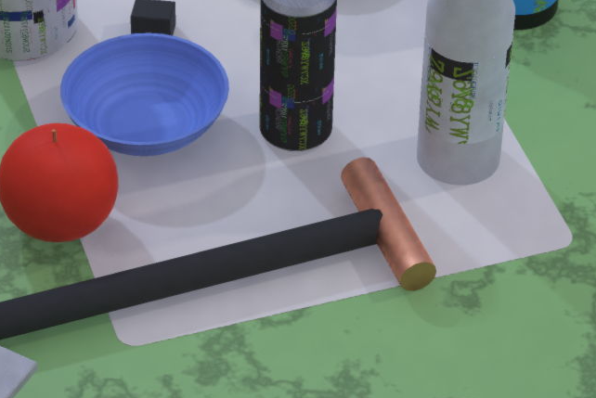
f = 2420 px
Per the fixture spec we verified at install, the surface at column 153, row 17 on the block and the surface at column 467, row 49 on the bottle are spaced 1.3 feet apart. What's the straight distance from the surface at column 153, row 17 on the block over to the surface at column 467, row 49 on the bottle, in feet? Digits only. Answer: 1.3
